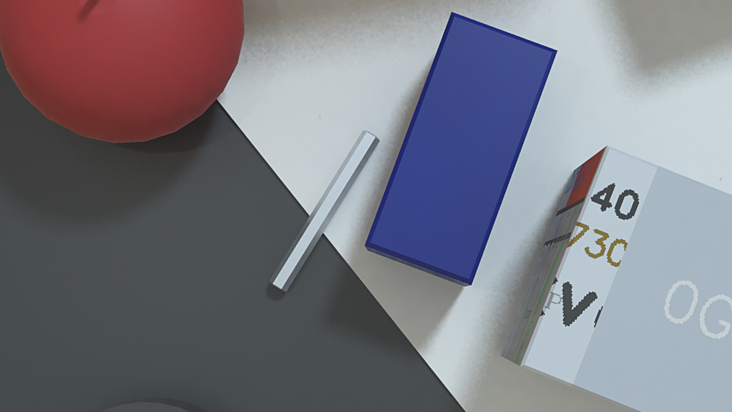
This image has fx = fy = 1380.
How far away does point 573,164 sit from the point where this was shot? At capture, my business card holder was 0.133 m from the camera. 0.427 m
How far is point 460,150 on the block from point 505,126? 0.014 m
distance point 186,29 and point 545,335 0.126 m
